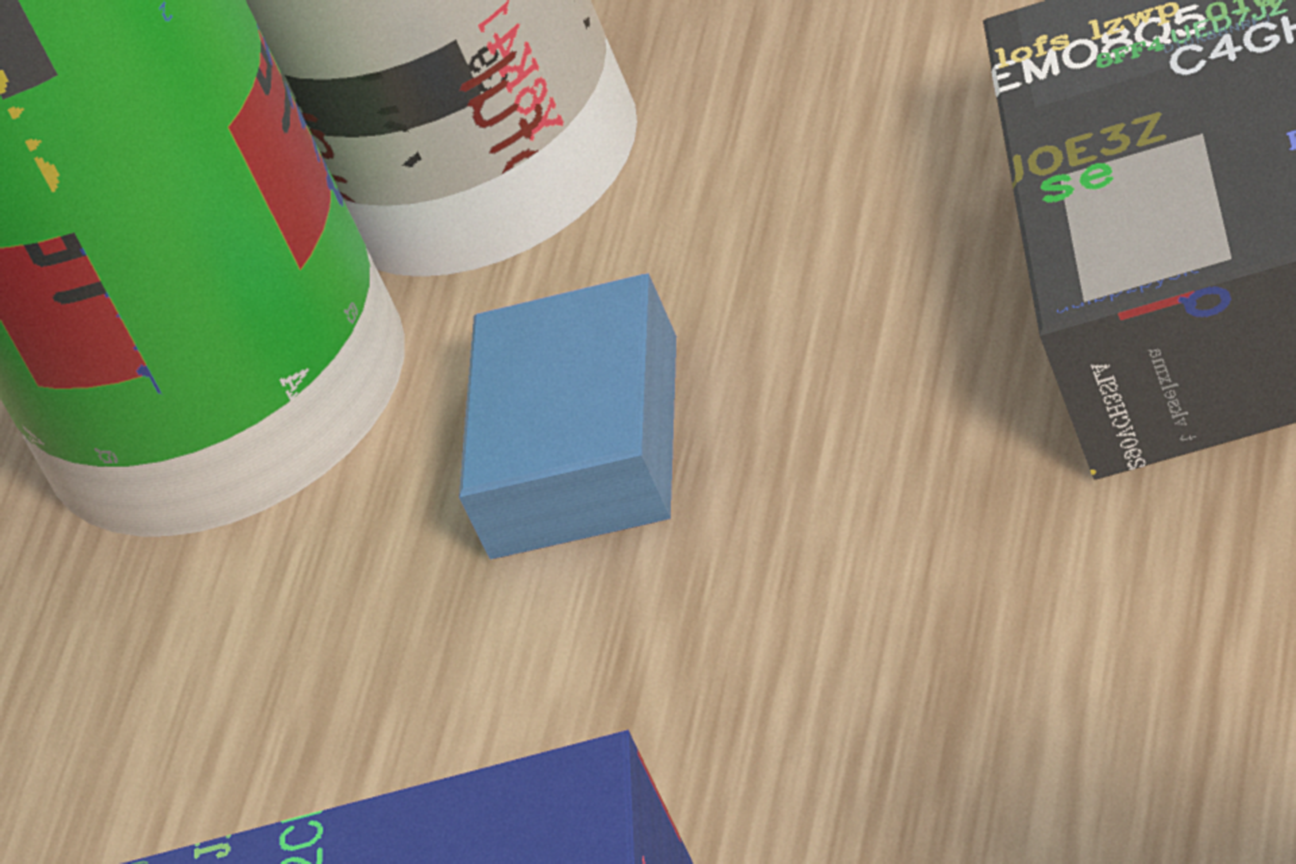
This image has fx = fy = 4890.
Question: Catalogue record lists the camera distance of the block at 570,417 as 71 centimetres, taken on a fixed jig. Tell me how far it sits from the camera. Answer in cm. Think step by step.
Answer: Depth = 71.0 cm (as stated)
No estimate is needed, so the answer is 71.0 cm.
